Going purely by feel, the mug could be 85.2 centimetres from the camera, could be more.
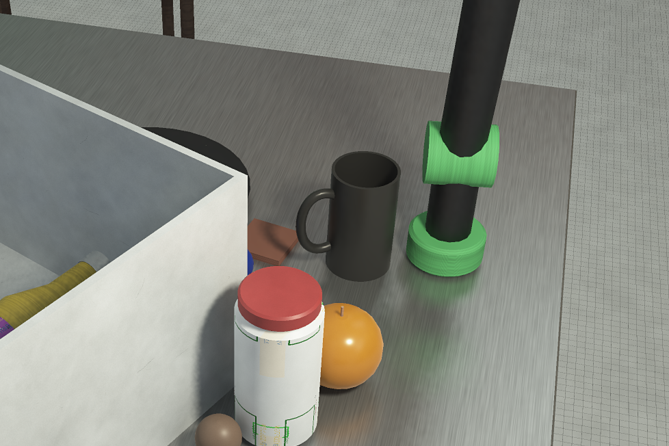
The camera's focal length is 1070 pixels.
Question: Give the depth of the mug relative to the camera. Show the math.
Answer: True size ≈ 9.6 cm
Edges: (299, 208), (395, 220)
Size in pixels = √((395 - 299)² + (220 - 208)²) = 97 px
Distance = focal length × true size / size in pixels = 1070 × 9.6 / 97 = 105.9 cm
